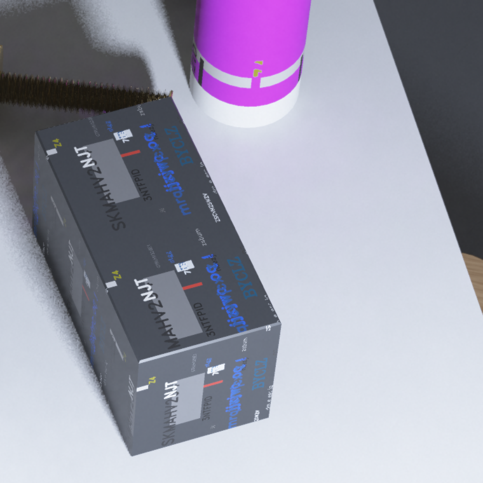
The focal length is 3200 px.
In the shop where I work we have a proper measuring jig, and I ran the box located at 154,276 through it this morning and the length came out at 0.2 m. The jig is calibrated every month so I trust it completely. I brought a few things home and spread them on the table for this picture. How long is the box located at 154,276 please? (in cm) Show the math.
Actual size ≈ 20.0 cm (given)
So the length is 20.0 cm.
